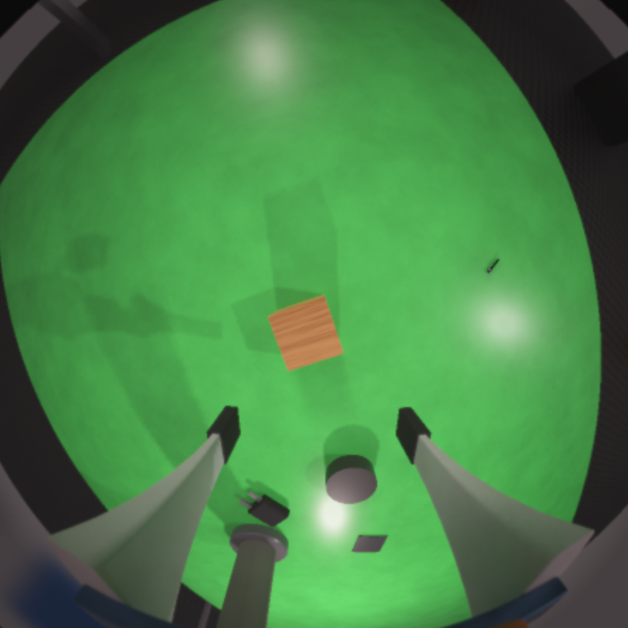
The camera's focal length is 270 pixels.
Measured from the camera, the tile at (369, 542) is 29.4 cm away.
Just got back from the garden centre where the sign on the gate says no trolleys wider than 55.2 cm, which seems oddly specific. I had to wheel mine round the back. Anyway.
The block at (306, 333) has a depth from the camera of 21.4 cm.
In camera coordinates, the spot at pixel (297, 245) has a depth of 25.3 cm.
